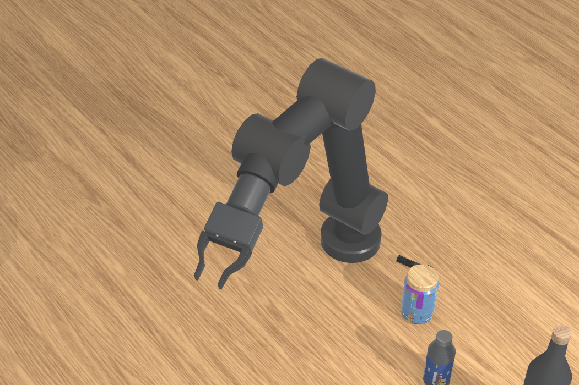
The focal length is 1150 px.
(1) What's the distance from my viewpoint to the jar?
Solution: 224 centimetres
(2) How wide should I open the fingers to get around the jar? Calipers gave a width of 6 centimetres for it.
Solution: 6 centimetres
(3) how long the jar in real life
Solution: 11 centimetres
